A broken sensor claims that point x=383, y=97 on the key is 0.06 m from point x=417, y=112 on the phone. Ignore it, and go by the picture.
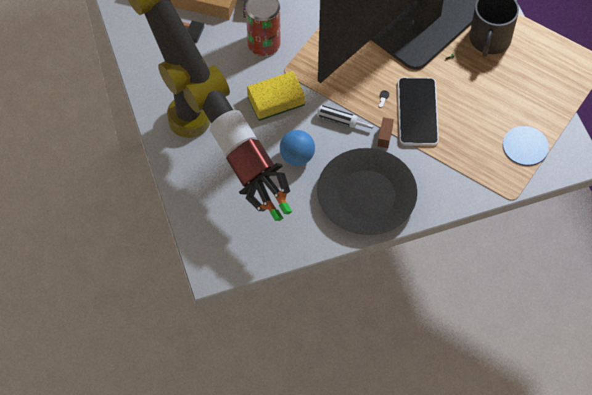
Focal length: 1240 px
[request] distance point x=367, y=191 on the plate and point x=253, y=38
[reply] 0.38 m
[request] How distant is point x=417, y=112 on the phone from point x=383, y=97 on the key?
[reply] 0.07 m
